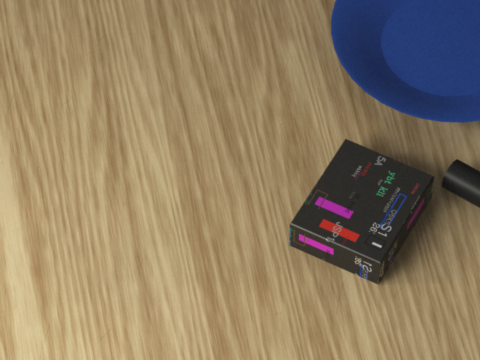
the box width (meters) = 0.08
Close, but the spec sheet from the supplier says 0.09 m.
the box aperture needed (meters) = 0.09
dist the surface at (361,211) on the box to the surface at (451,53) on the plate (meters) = 0.22
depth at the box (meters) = 1.91
